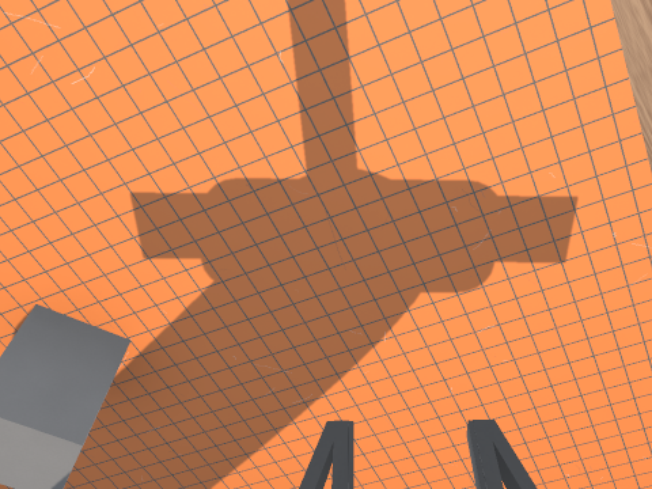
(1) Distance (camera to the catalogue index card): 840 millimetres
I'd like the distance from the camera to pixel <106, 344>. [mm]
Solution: Roughly 294 millimetres.
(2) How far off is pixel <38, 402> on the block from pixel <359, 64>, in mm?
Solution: Roughly 168 millimetres.
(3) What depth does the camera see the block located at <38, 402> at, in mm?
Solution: Roughly 260 millimetres.
